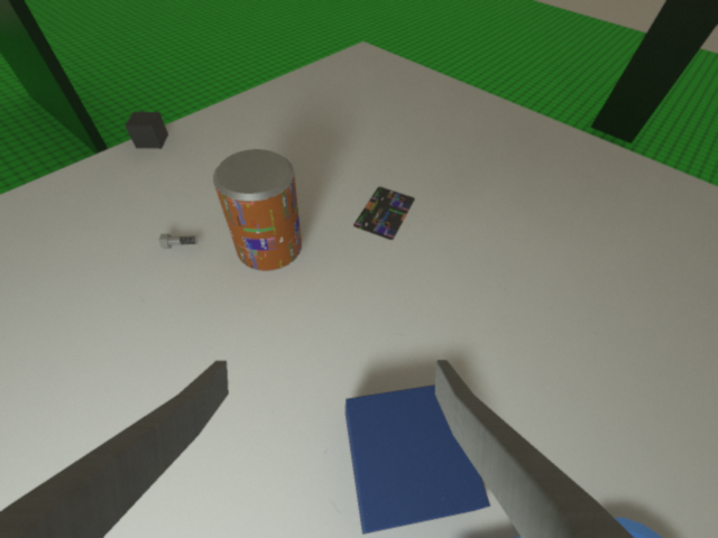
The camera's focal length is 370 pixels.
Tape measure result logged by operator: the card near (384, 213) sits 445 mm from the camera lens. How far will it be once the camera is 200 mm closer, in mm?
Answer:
245
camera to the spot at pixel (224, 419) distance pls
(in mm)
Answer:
292
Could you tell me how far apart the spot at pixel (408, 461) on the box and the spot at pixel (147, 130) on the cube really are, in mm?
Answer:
497
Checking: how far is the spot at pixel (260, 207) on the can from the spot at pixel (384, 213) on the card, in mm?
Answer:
176
